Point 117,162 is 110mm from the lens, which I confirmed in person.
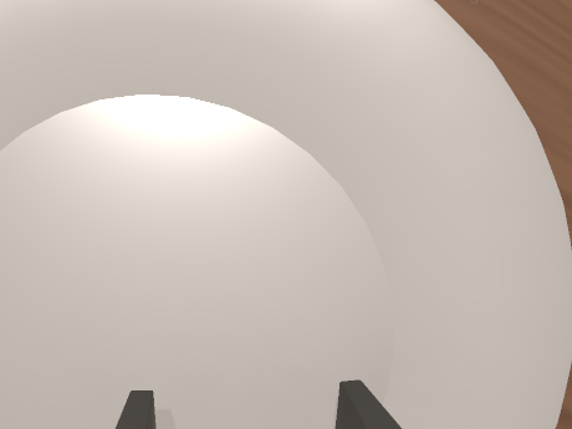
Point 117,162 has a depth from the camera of 110mm.
